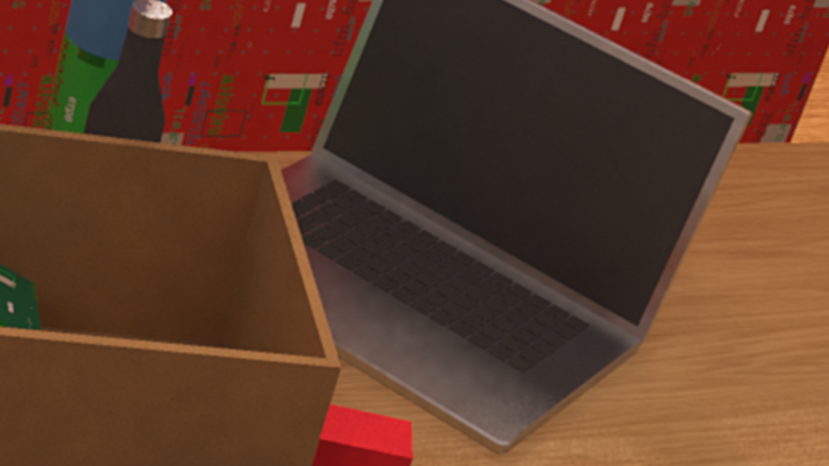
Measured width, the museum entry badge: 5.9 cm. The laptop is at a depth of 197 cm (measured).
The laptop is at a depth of 197 cm.
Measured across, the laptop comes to 34 cm.
